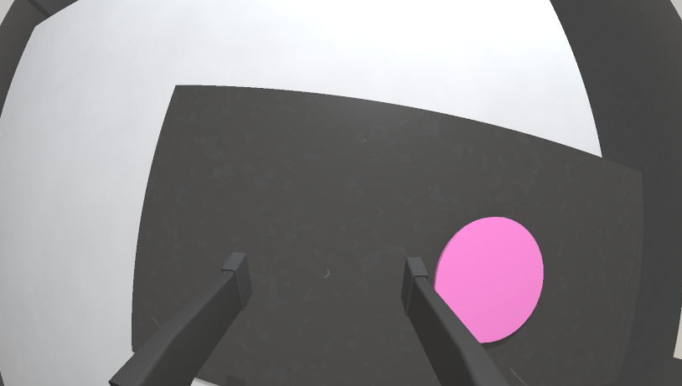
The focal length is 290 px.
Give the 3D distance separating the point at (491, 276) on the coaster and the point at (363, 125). About 5.8 in, straight-line.
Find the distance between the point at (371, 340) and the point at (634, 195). Around 12.2 in.
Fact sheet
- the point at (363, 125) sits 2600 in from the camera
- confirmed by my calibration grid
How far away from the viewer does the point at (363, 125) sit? I think there's been a mix-up: it looks like 8.2 in, not 2600 in.
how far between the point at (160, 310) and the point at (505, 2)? 17.5 in or so.
